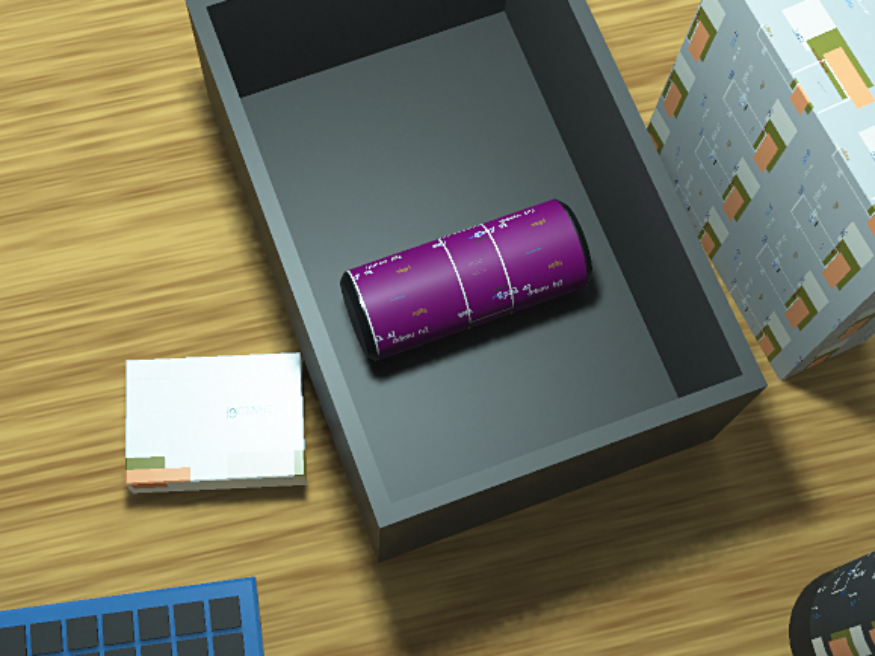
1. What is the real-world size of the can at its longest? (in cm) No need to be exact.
14 centimetres.
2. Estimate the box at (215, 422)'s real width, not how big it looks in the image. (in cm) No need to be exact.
10 centimetres.
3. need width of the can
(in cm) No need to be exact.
5 centimetres.
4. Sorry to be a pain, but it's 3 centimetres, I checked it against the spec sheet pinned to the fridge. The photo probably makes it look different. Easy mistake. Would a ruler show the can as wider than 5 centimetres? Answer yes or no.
No.
